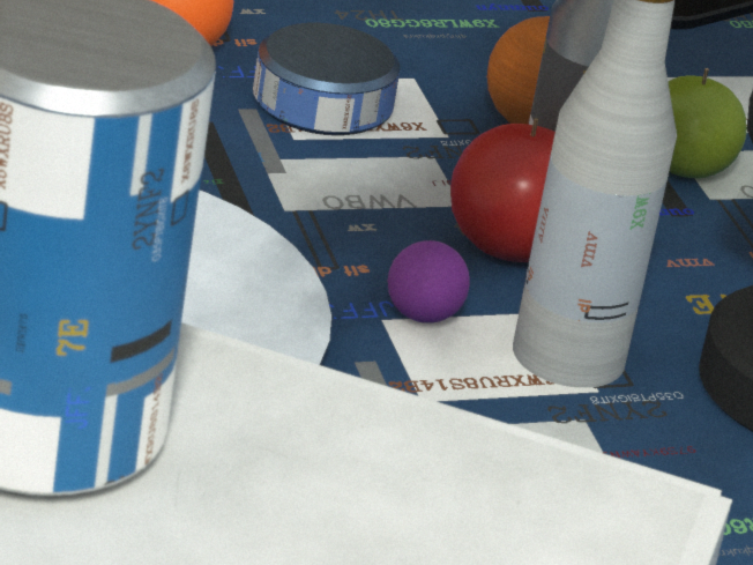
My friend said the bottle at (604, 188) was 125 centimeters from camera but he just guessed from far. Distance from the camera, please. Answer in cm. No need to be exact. 124 centimeters
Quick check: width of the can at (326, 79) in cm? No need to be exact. 8 centimeters
